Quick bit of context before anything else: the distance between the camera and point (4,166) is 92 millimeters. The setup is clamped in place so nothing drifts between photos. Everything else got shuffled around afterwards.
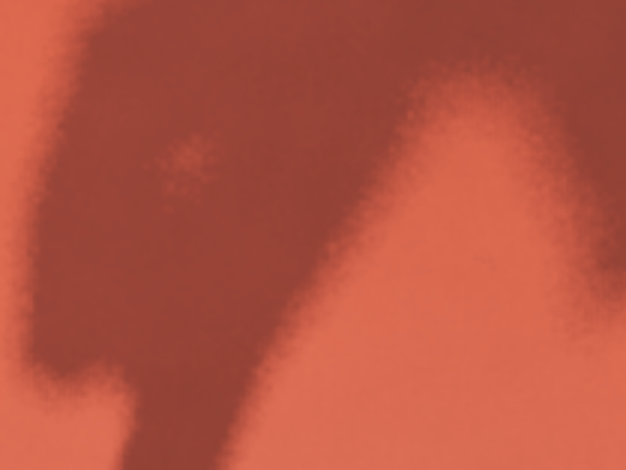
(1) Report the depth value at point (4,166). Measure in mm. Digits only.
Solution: 92
